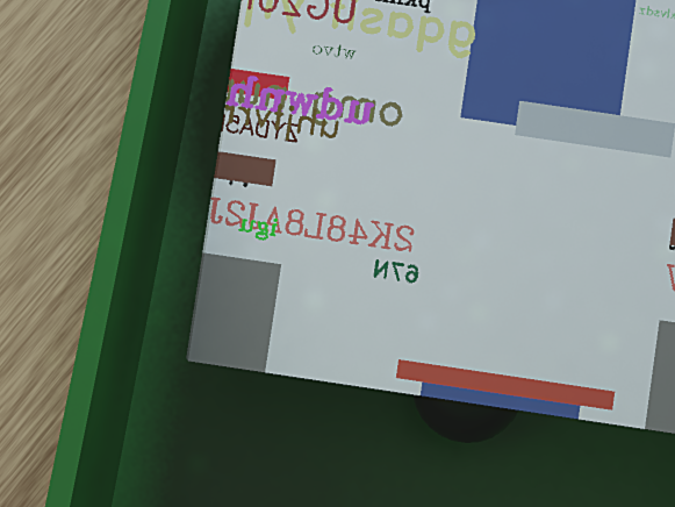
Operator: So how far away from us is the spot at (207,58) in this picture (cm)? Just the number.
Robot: 54
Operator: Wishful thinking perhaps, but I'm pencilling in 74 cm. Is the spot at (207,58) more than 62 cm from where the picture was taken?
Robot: No
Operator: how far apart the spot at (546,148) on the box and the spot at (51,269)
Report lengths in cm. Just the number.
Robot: 20
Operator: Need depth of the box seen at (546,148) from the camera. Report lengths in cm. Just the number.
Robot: 42
